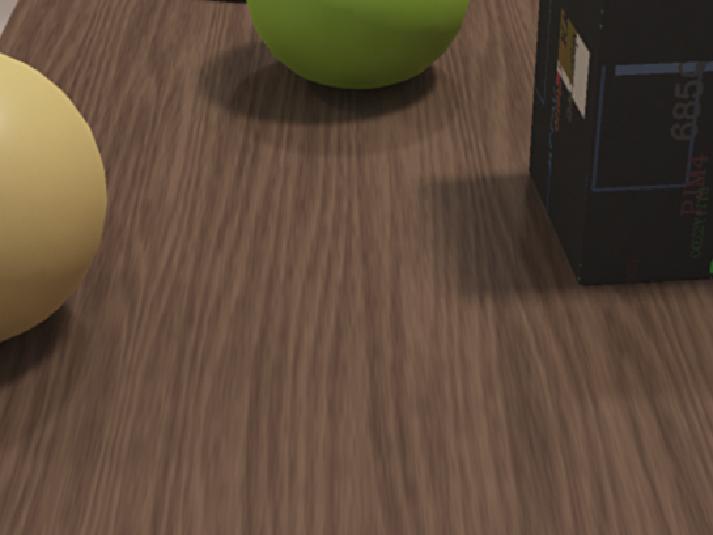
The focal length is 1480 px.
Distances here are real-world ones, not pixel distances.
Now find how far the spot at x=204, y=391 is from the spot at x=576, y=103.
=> 11 centimeters
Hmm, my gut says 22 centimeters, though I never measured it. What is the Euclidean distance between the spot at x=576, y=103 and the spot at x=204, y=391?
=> 11 centimeters
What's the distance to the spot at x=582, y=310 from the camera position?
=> 34.6 centimeters
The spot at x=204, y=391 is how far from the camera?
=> 31.8 centimeters
